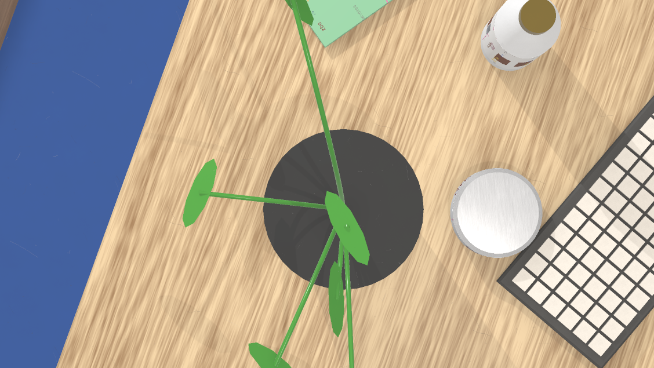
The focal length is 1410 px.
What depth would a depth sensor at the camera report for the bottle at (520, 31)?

1.21m

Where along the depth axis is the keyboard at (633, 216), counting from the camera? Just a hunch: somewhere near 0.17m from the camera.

1.35m

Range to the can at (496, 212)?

1.33m

